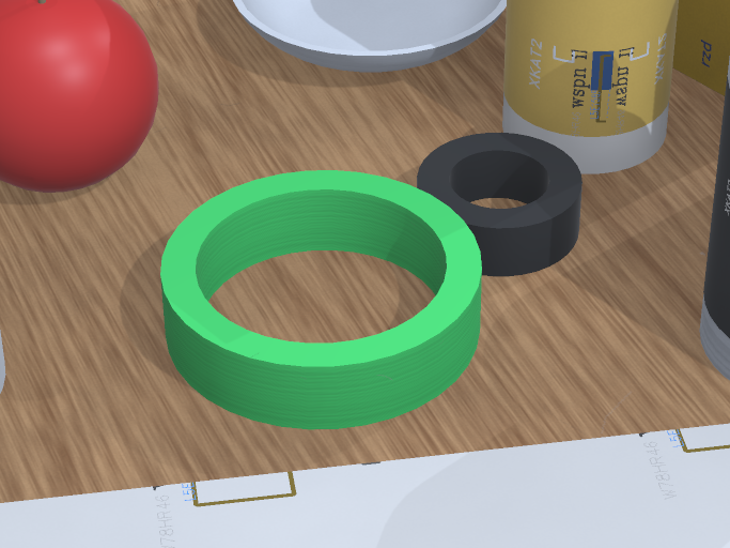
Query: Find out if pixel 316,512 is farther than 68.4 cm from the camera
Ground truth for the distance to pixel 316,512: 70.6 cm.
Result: Yep.
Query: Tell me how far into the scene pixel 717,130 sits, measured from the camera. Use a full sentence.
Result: Pixel 717,130 has a depth from the camera of 87 cm.
